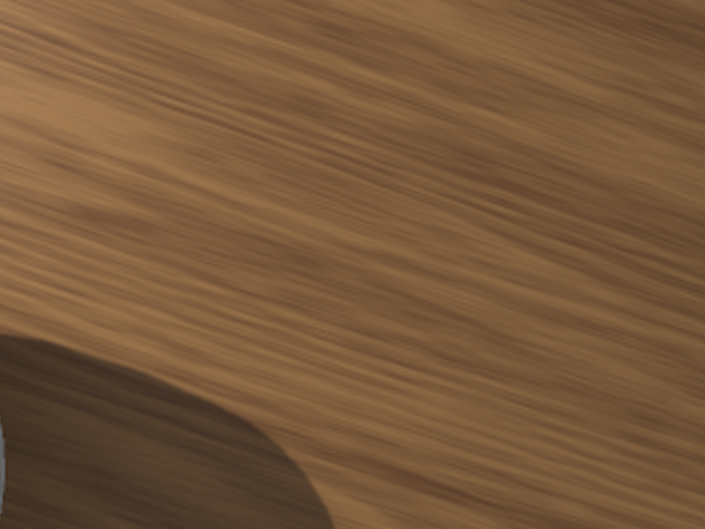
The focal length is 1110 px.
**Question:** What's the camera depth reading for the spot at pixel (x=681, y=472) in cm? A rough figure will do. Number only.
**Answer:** 32

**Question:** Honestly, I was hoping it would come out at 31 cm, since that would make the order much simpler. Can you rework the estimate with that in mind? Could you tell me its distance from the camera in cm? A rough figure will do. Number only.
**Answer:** 32

